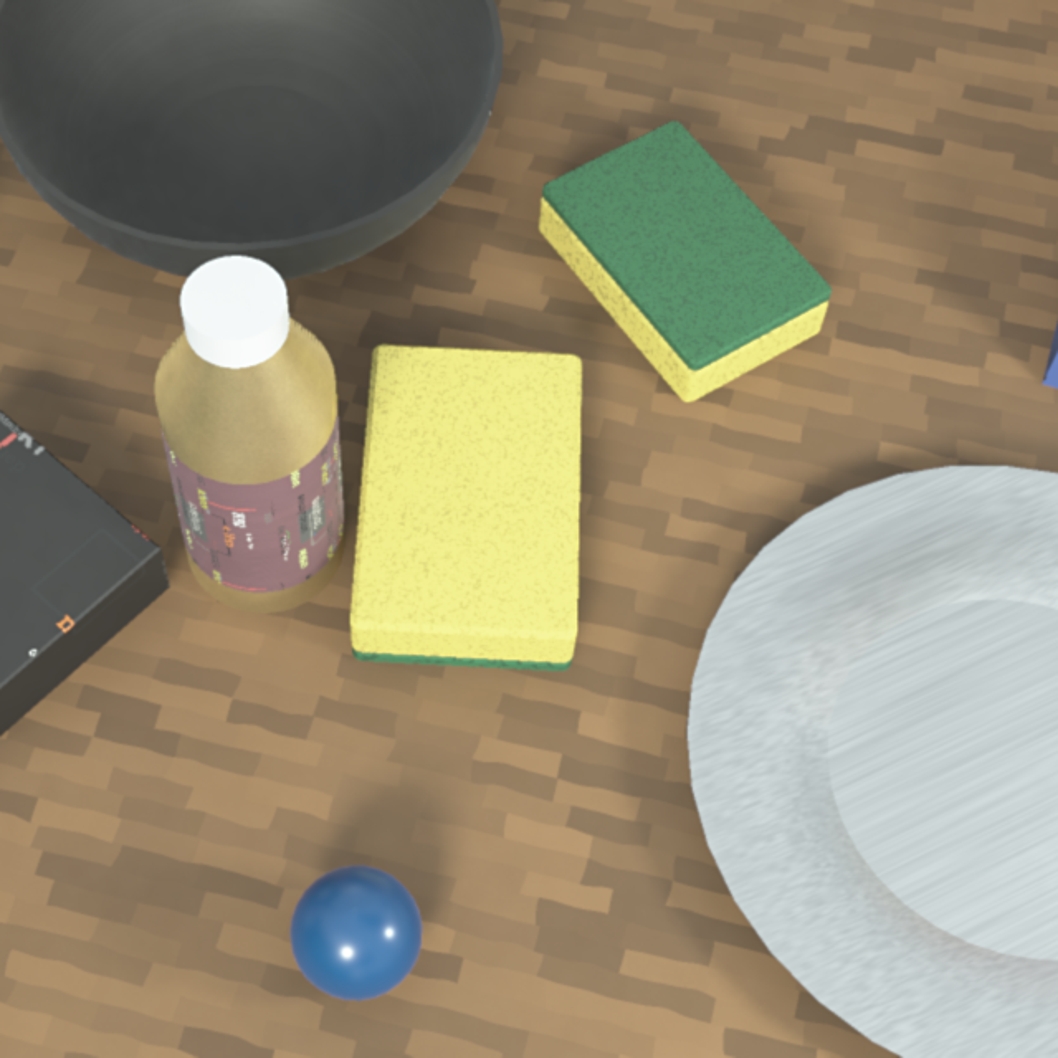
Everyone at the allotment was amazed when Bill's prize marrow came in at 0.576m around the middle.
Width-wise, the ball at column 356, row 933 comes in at 0.038m.
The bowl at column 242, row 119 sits 0.756m from the camera.
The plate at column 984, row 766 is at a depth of 0.621m.
